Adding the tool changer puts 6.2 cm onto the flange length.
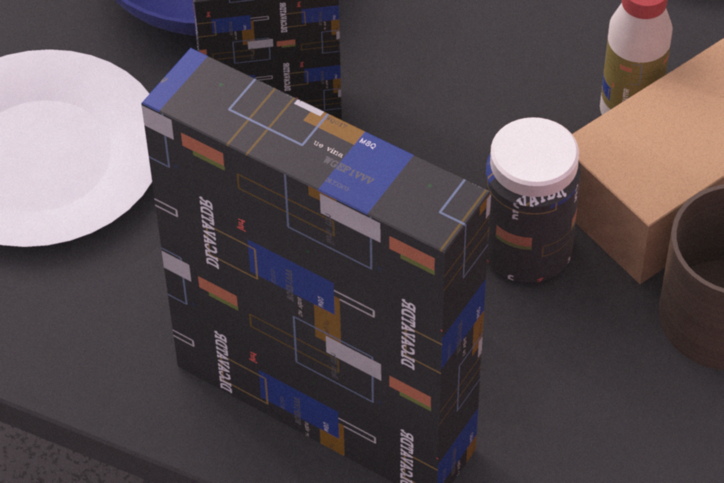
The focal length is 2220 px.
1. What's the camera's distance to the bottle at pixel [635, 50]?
148.7 cm
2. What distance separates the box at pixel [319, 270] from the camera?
124.9 cm
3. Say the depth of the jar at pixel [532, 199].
140.3 cm
